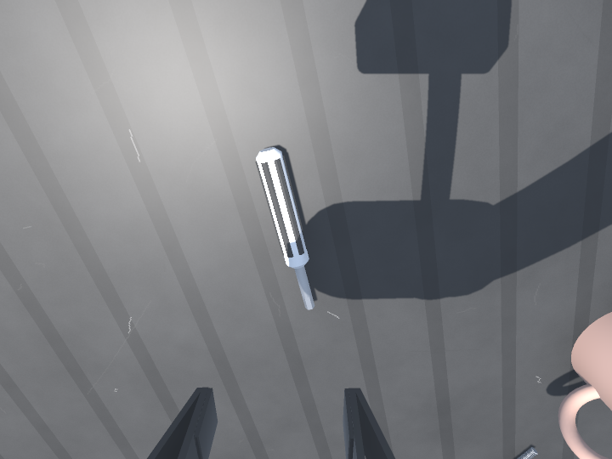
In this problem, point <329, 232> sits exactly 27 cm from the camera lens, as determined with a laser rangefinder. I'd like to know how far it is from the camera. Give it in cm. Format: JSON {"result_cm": 27}
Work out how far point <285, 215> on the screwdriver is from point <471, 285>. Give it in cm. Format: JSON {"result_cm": 16.2}
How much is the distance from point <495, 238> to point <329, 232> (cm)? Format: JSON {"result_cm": 12.6}
